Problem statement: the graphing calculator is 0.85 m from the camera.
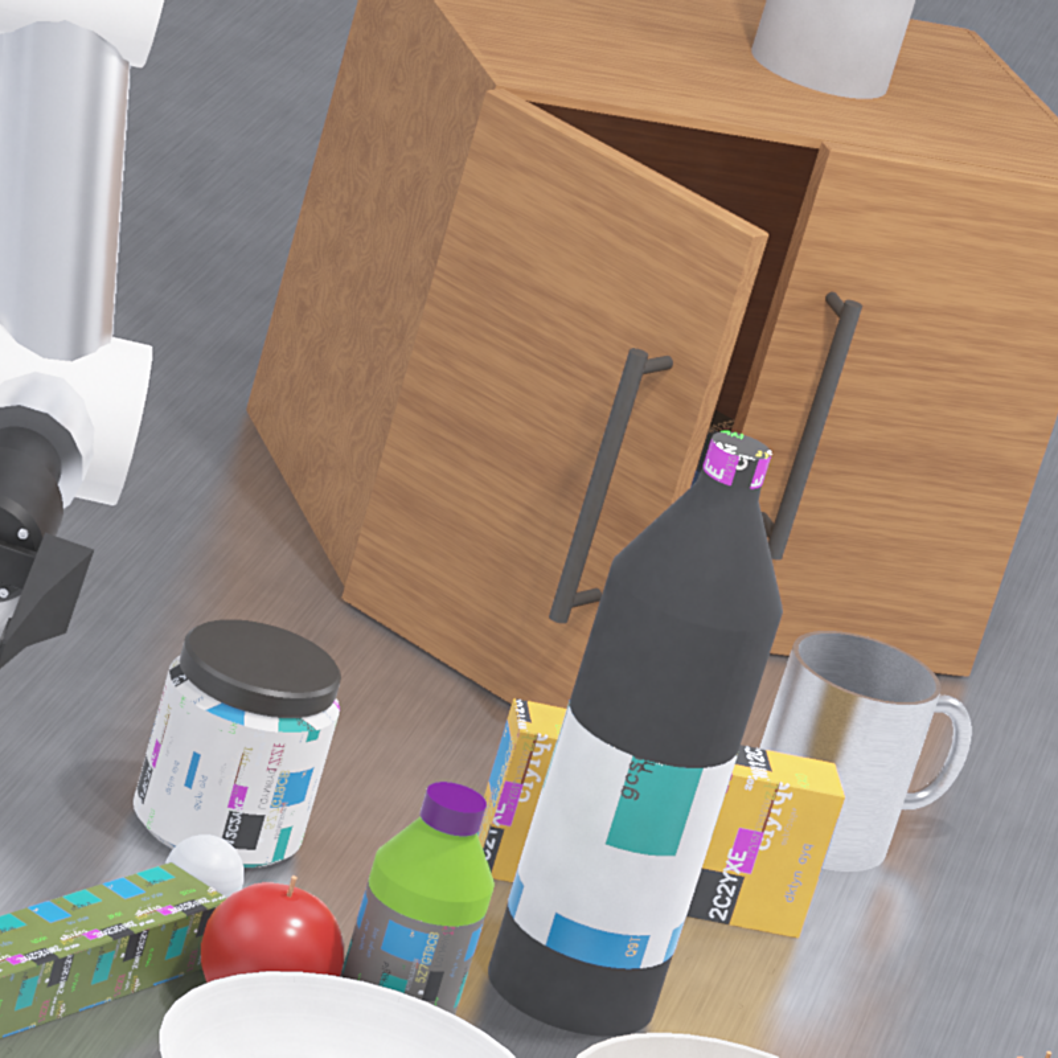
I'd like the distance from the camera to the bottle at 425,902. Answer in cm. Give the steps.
Real span ≈ 10.4 cm
Opposite edges: (398, 991), (461, 784)
Apparent span = √((461 − 398)² + (991 − 784)²) = 216 px
Focal length ≈ 5140 px
Depth = focal length × real span ÷ apparent span = 5140 × 10.4 ÷ 216 = 247.5 cm
